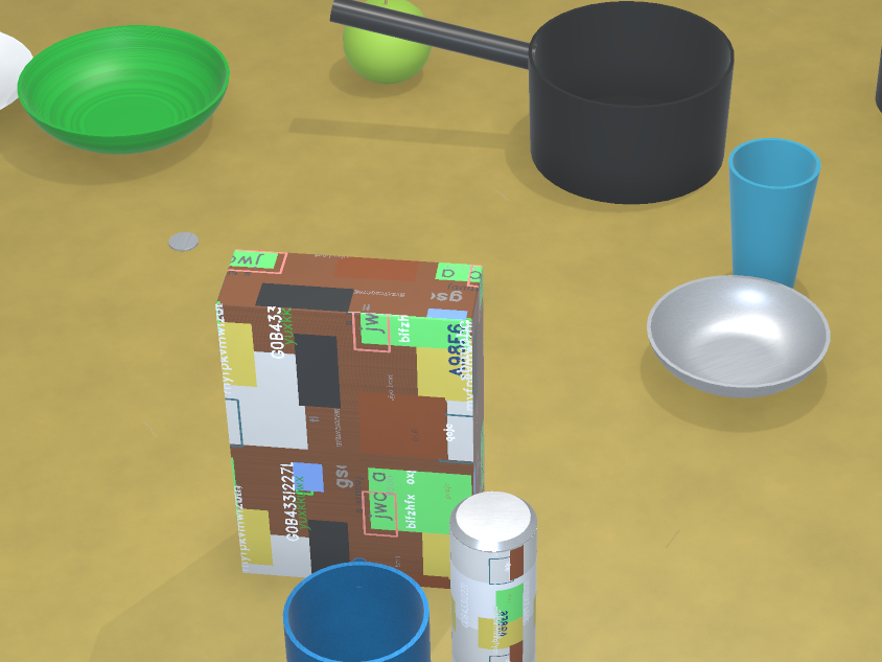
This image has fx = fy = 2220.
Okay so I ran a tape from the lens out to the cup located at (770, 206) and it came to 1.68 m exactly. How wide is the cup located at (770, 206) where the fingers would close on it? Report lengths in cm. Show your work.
Depth ≈ 168.0 cm (from the question)
Endpoints: (730, 200), (809, 218)
Span in pixels = √((809 - 730)² + (218 - 200)²) = 81 px
Real span = depth · span in pixels / focal length = 168.0 · 81 / 2220 = 6.1 cm
